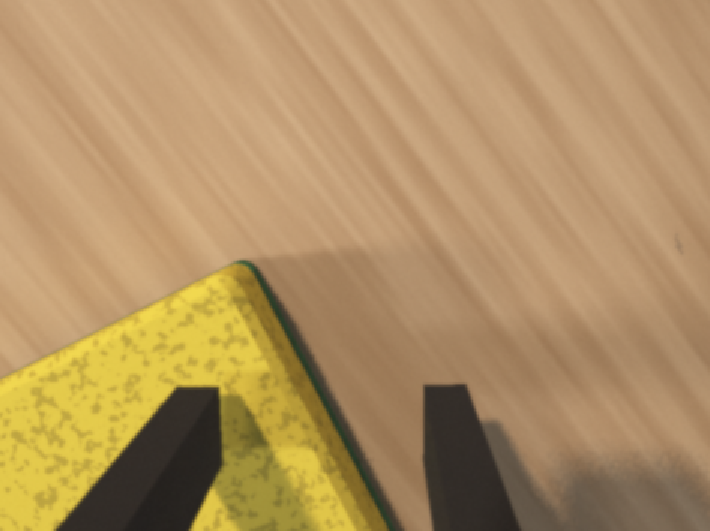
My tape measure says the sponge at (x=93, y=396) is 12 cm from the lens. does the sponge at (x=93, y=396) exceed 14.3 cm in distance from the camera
No.

